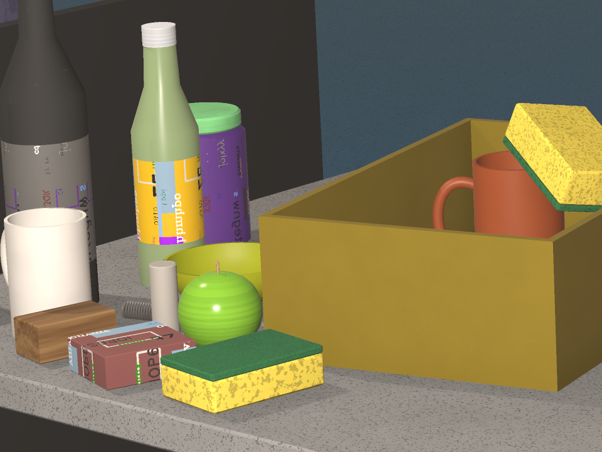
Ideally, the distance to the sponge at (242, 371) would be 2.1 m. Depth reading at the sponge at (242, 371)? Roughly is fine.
~2.5 m.
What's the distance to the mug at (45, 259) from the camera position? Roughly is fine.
~2.7 m.
